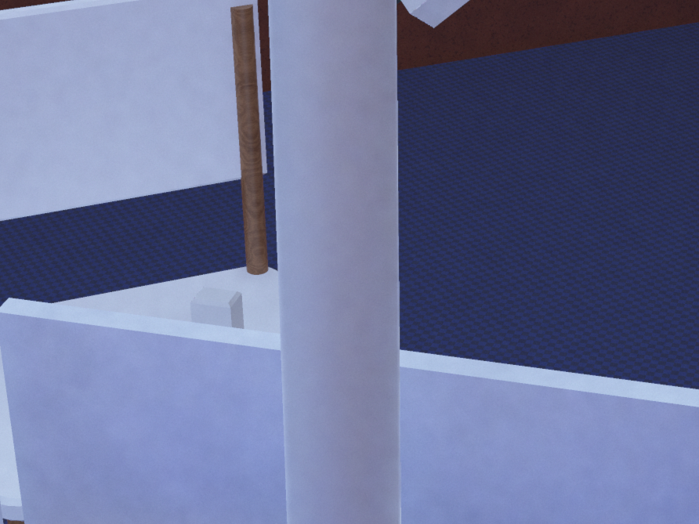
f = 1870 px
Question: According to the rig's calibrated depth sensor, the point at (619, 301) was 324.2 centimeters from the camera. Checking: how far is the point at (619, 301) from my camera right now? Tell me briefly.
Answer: 324.2 centimeters from the camera.

